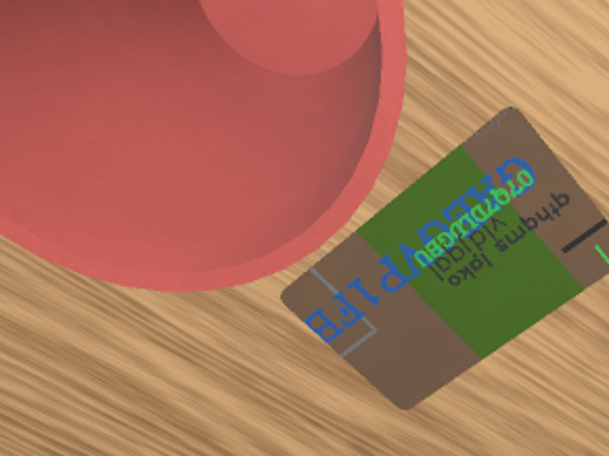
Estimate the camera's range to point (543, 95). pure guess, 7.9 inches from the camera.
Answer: 6.7 inches
